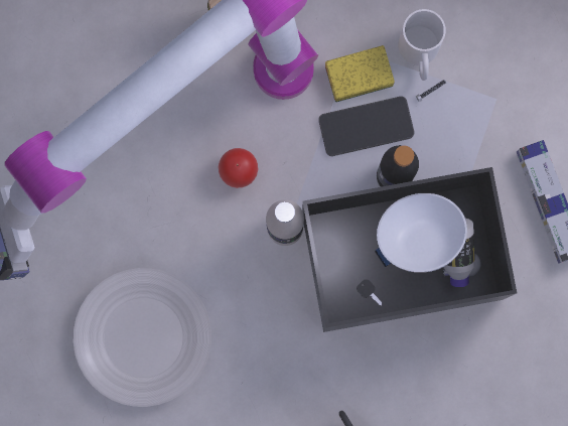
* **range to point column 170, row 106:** 2.7 m
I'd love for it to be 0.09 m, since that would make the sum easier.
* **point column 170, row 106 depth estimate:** 2.7 m
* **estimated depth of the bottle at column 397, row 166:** 2.49 m
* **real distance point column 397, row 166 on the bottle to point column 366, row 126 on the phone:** 0.21 m
